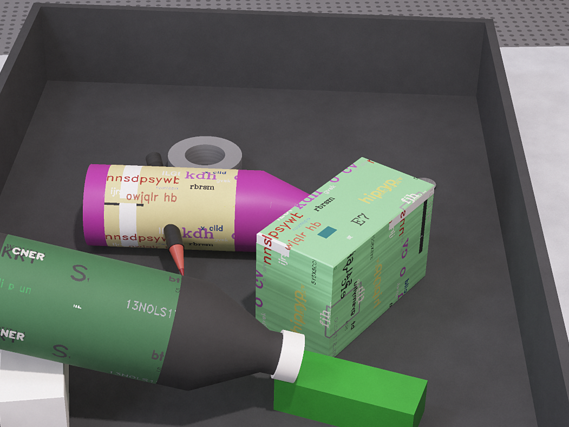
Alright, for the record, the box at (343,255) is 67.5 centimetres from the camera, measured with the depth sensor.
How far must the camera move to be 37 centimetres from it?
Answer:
30.5 centimetres.
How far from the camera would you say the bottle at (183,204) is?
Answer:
75.8 centimetres.
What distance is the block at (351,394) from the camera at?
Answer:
65.1 centimetres.
